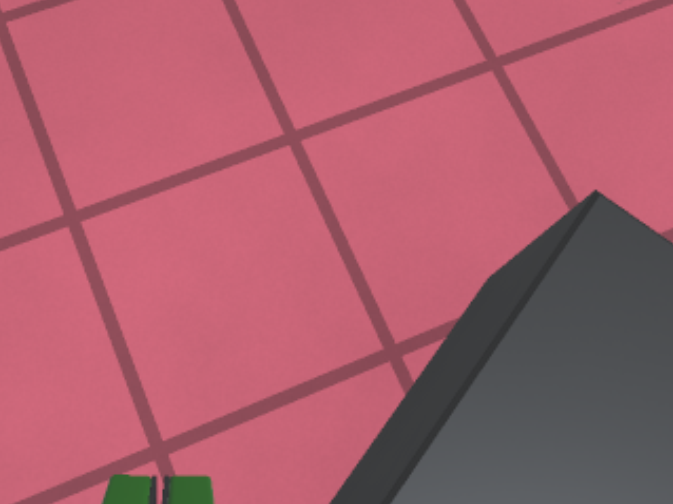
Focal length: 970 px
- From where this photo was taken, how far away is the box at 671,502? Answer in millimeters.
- 125mm
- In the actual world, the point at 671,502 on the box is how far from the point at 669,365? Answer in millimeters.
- 17mm
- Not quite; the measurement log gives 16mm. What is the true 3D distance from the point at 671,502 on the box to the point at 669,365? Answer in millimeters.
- 16mm
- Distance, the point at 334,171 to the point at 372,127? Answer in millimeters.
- 12mm
